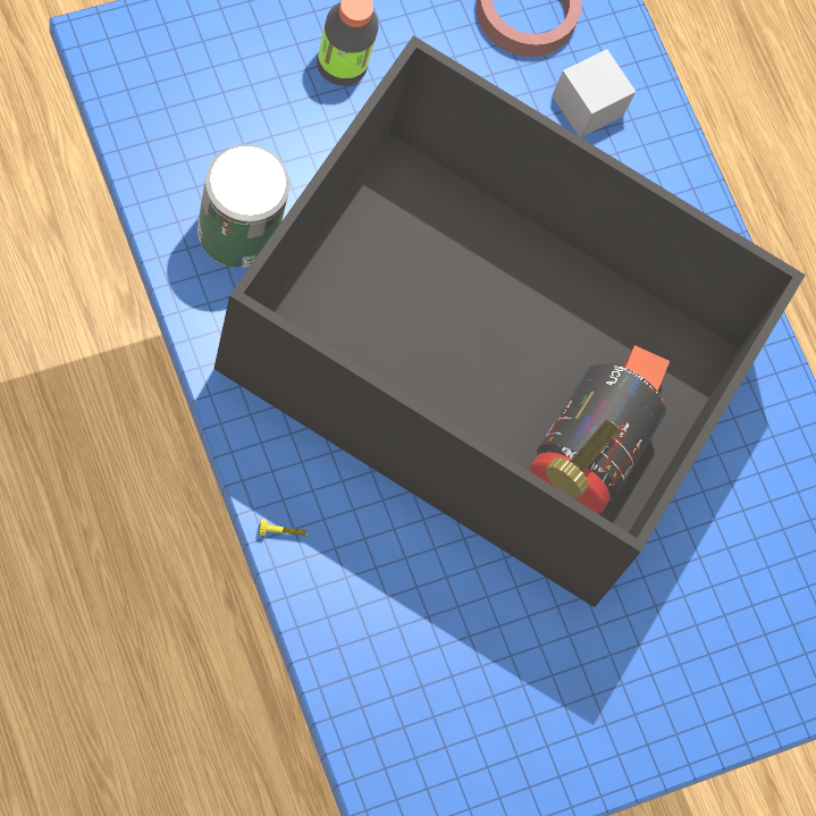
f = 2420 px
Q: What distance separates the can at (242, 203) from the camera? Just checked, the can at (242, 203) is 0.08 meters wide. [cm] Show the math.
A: Physical size ~ 8.0 cm (as stated)
Opposite edges: (203, 196), (282, 216)
Size in pixels = sqrt((282 - 203)**2 + (216 - 196)**2) = 81 px
Distance from the camera = focal length * physical size / size in pixels = 2420 * 8.0 / 81 = 239.0 cm
